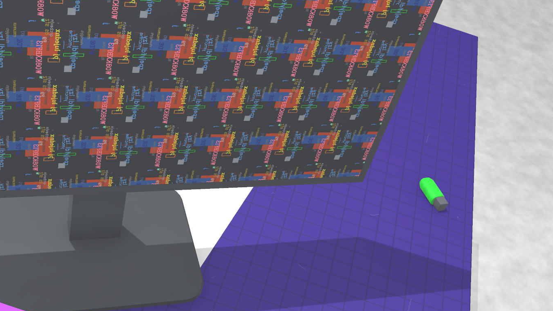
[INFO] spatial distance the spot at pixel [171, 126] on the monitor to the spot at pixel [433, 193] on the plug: 43.1 cm
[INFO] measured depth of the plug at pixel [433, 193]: 102.3 cm
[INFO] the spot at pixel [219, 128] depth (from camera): 75.9 cm
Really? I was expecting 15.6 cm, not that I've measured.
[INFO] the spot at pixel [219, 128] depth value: 75.9 cm
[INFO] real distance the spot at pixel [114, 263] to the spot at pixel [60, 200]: 10.8 cm
